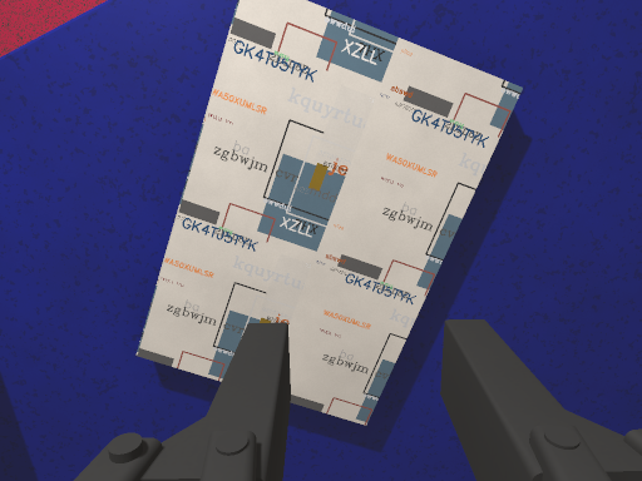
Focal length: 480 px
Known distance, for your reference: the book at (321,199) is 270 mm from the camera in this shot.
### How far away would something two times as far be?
540 mm

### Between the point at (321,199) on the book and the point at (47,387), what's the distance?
about 230 mm

